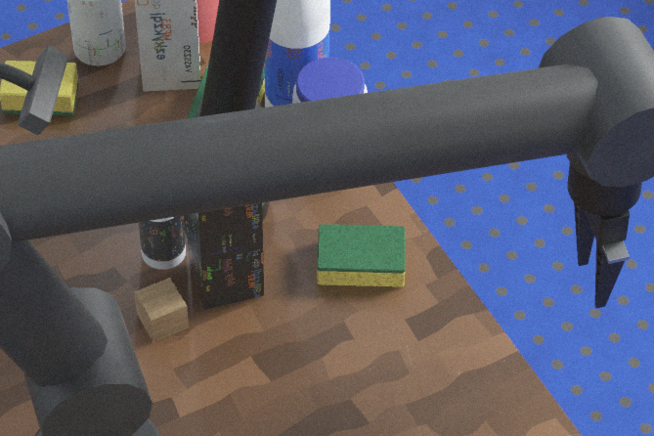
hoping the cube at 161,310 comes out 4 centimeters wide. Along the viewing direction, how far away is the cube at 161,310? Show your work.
Physical span ≈ 5.2 cm
Edge pixels: (140, 318), (183, 300)
Span in the image = √((183 − 140)² + (318 − 300)²) = 47 px
Focal length ≈ 1860 px
Distance from the camera = focal length × physical span / span in the image = 1860 × 5.2 / 47 = 205.8 cm
